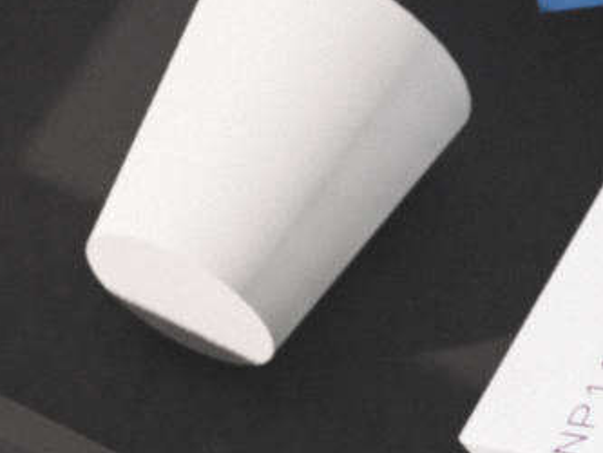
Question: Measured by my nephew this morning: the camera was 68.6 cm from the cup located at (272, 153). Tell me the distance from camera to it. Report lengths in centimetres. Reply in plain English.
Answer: The depth is 68.6 cm.

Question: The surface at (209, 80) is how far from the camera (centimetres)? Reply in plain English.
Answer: 69.5 cm.

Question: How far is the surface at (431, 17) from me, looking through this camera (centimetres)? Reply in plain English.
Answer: It's 76.7 cm away.

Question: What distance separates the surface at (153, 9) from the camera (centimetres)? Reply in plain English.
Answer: 77.1 cm from the camera.

